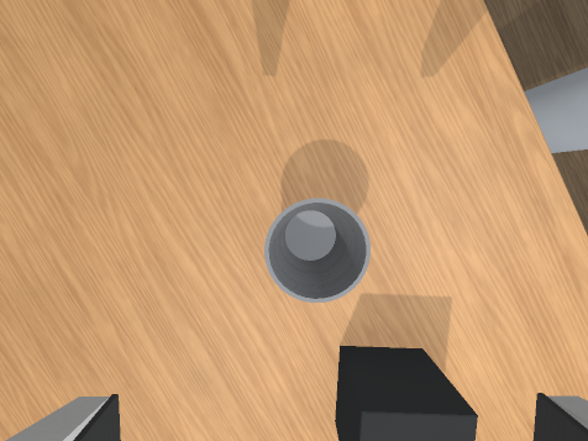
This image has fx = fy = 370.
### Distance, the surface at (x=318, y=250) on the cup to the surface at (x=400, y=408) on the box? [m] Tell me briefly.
approx 0.135 meters

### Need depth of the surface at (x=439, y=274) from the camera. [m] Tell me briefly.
I'd say 0.331 meters.

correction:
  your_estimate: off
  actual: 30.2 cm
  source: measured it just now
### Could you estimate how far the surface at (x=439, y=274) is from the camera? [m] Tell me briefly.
The camera is 0.302 meters from the surface at (x=439, y=274).

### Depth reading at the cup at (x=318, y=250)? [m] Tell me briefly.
That's 0.294 meters.

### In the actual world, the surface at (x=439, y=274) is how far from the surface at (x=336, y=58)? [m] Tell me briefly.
I get 0.19 meters.

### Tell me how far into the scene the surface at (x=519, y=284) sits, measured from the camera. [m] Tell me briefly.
The camera is 0.304 meters from the surface at (x=519, y=284).

